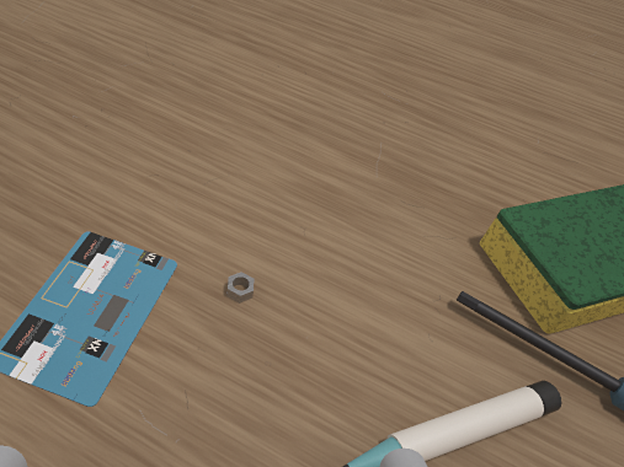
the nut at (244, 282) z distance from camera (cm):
27
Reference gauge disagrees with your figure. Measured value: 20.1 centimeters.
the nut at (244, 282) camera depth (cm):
20.1
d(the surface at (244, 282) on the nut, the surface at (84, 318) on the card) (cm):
5.9
